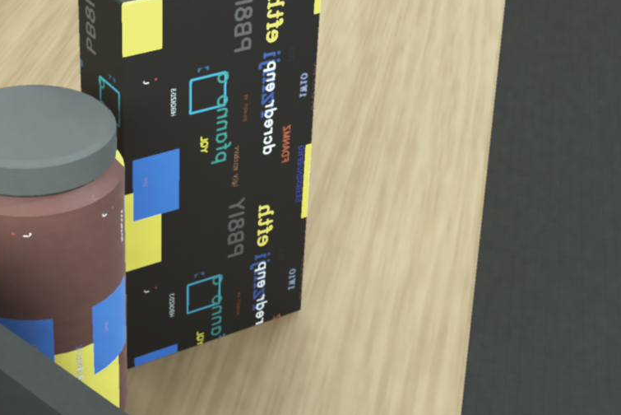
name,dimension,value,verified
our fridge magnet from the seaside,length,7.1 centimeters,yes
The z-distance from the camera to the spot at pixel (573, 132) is 280.7 centimeters.
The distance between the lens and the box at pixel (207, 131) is 57 centimeters.
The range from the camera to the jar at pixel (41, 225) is 49.6 centimeters.
